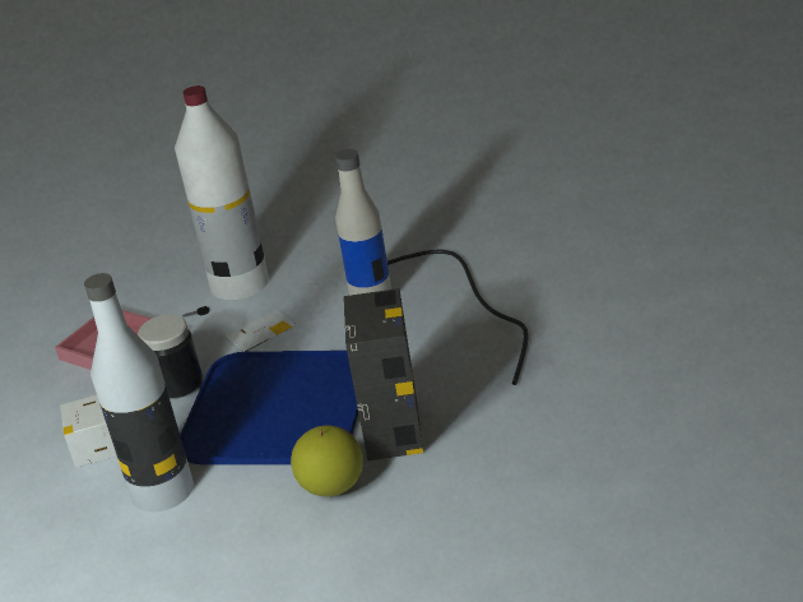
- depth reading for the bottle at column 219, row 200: 1.82 m
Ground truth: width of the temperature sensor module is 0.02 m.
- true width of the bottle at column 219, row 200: 0.09 m
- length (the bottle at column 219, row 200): 0.32 m
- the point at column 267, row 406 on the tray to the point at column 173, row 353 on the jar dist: 0.14 m
